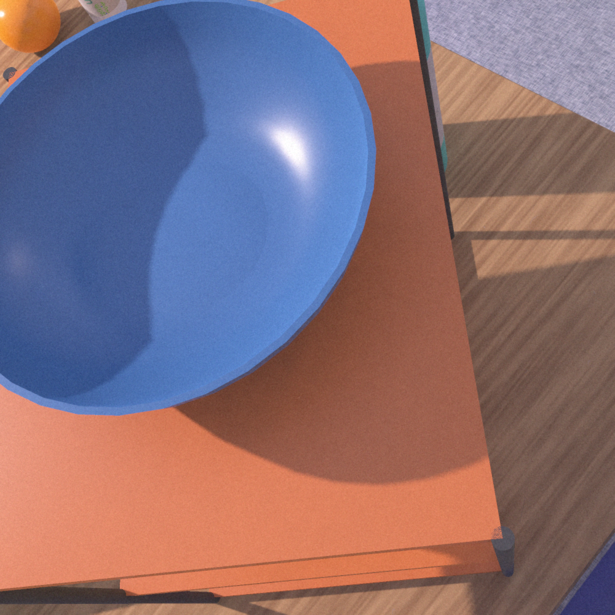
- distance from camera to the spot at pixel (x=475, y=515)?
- Around 0.26 meters
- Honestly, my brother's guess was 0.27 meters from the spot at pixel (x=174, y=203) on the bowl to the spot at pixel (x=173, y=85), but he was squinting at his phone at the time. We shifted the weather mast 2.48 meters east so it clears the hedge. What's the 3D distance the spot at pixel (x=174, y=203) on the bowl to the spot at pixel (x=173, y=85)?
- Around 0.06 meters
